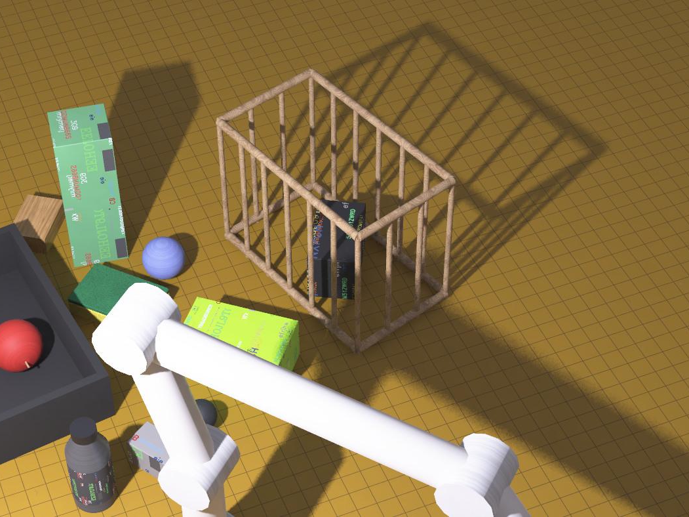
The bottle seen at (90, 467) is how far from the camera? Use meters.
1.81 metres.
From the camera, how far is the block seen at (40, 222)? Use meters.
2.17 metres.
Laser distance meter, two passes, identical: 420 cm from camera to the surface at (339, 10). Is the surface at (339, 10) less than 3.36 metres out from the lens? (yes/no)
No.
